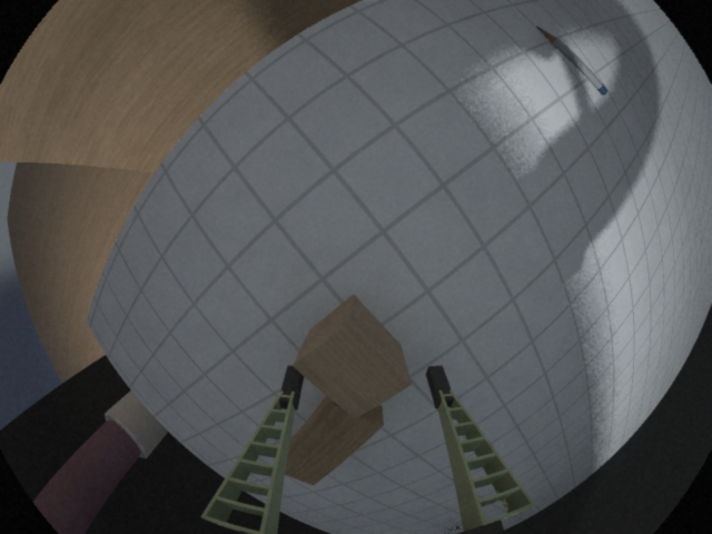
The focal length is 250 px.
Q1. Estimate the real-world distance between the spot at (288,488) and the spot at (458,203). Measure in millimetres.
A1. 328 mm

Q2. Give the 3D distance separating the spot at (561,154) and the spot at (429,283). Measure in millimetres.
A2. 138 mm

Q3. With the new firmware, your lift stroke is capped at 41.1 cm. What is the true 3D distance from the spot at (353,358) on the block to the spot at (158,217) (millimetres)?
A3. 167 mm

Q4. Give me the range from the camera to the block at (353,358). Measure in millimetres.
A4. 109 mm

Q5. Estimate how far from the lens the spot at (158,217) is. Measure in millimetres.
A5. 140 mm

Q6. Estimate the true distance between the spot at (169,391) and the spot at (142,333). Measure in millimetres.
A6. 63 mm

